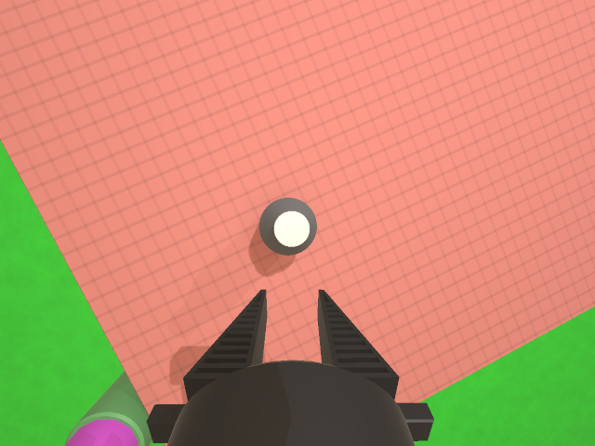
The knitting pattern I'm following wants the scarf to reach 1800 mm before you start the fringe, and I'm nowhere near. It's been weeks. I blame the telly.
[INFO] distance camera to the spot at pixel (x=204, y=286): 343 mm
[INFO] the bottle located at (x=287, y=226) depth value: 224 mm
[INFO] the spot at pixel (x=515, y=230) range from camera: 389 mm
